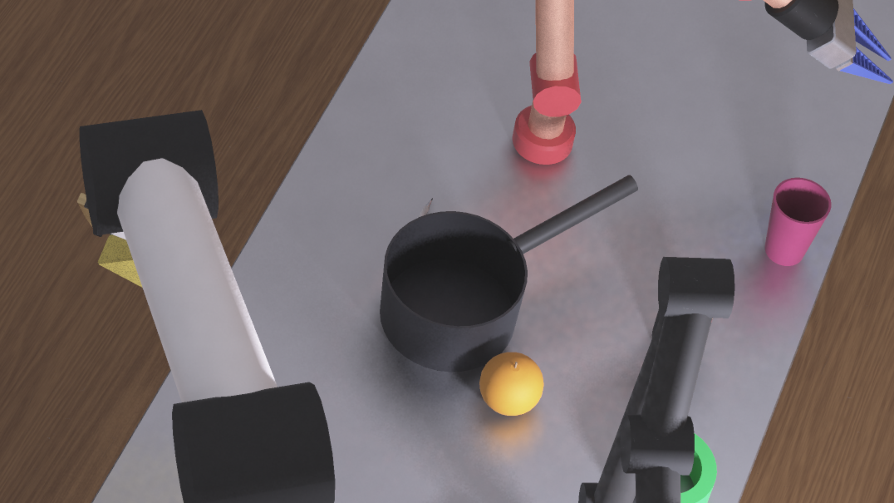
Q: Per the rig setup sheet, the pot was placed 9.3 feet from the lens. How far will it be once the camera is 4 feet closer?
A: 5.3 feet.
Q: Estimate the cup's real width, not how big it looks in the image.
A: 0.2 feet.
